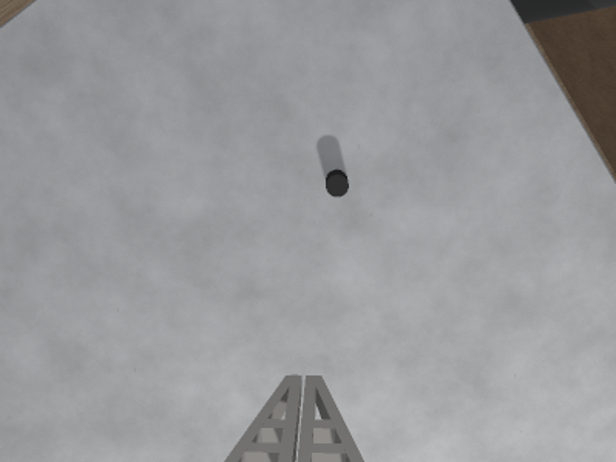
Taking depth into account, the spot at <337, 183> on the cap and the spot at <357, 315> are 132 mm apart.
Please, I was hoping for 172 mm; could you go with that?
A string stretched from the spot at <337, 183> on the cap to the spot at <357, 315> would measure 132 mm.
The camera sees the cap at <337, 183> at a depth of 439 mm.
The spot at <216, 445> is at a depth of 545 mm.
